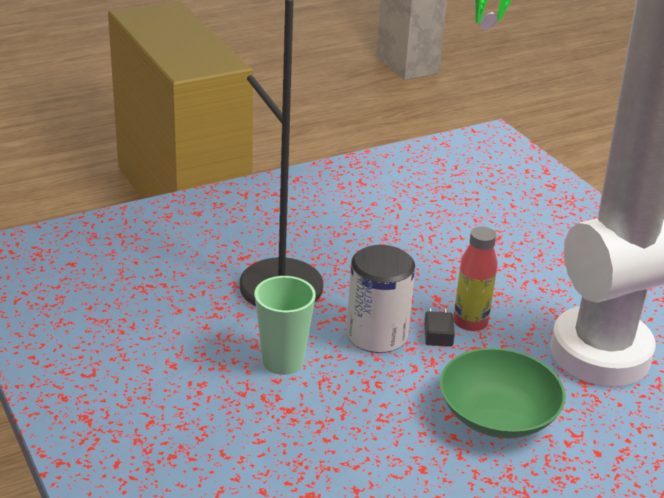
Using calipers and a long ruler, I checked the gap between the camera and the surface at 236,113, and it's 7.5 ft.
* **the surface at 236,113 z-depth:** 7.5 ft.
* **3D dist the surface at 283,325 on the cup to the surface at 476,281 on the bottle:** 0.7 ft.
